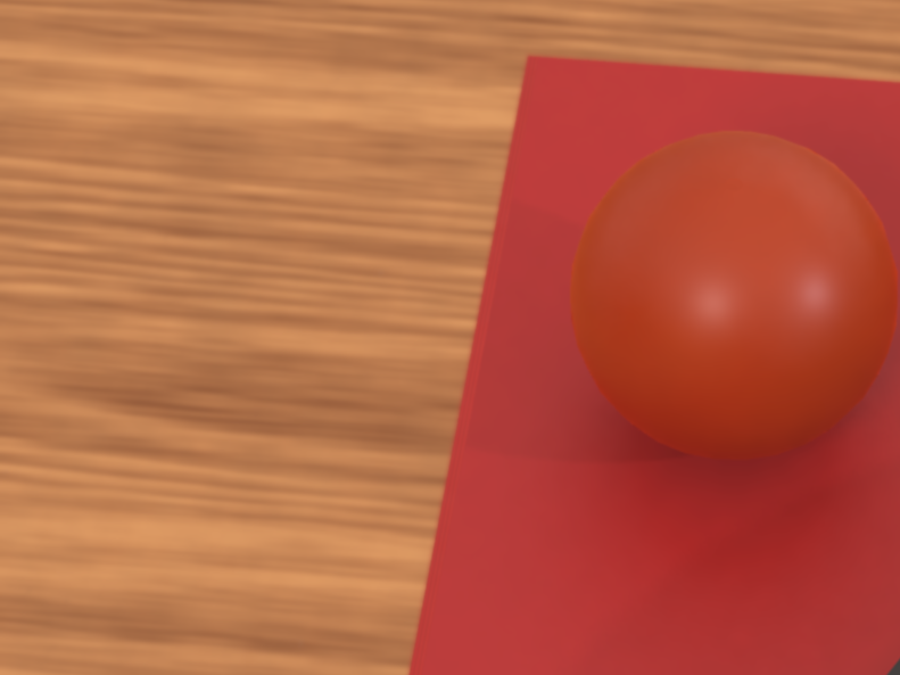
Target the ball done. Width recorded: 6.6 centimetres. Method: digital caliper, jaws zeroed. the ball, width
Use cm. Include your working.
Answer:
Real size ≈ 6.6 cm, as given
Answer: 6.6 cm
